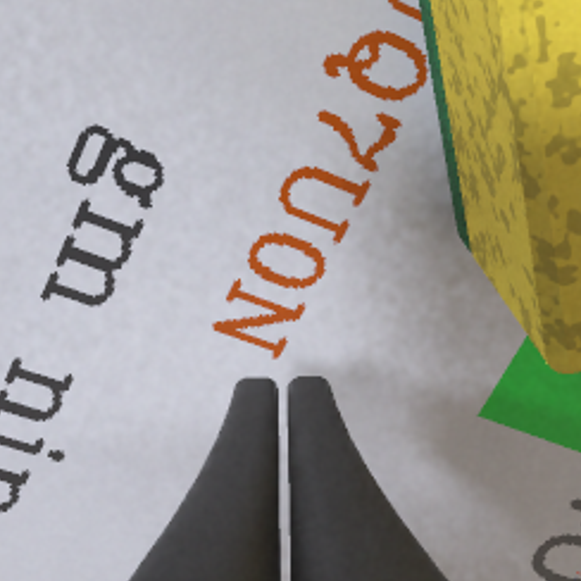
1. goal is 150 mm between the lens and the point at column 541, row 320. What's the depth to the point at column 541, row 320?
110 mm
